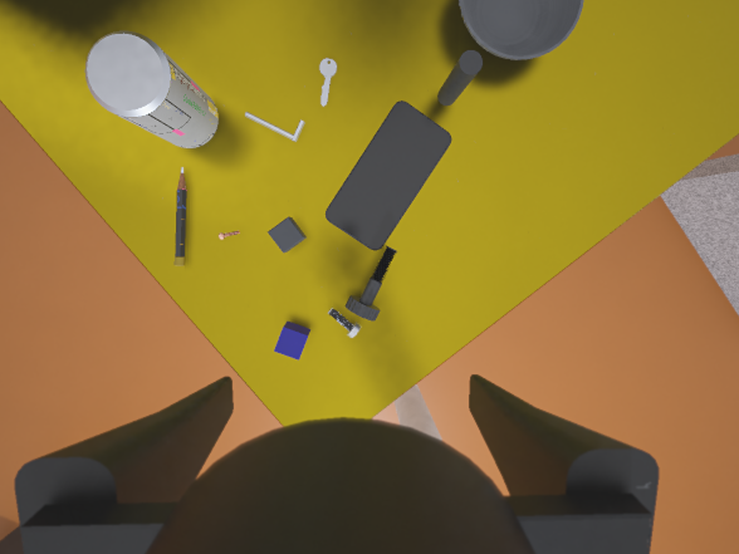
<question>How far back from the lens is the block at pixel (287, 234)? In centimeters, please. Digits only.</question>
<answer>41.5</answer>
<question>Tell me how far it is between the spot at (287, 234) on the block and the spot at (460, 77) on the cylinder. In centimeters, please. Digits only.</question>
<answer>23.3</answer>
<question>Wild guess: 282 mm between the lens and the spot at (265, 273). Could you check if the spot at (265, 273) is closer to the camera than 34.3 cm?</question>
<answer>No.</answer>
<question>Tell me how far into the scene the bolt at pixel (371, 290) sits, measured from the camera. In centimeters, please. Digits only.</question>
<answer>42.8</answer>
